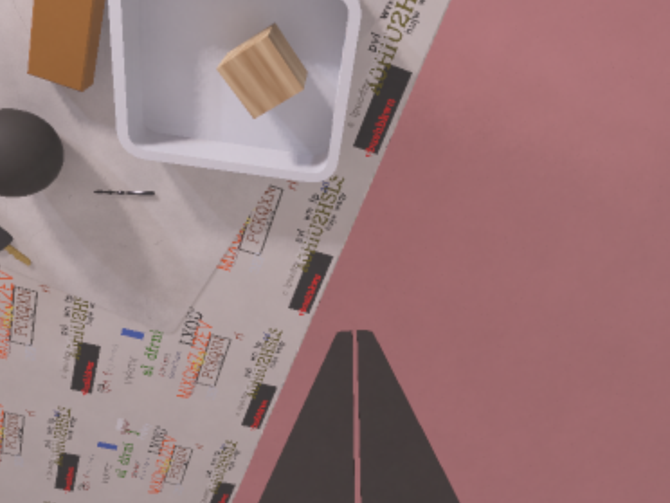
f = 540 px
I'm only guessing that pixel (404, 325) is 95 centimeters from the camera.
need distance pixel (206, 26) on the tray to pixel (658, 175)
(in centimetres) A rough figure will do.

~147 centimeters

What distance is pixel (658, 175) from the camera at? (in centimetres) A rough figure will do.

~146 centimeters

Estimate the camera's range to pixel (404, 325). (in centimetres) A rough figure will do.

~180 centimeters

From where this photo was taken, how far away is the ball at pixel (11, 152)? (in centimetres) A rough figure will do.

~40 centimeters

